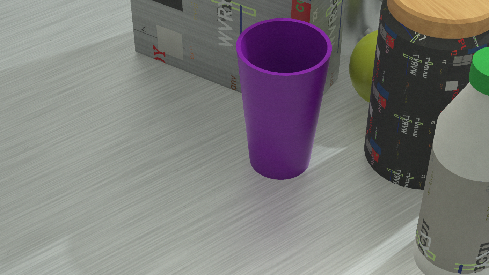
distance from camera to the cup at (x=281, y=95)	62.5 cm
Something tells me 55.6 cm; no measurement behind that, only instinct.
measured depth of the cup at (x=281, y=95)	62.5 cm
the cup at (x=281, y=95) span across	5.6 cm
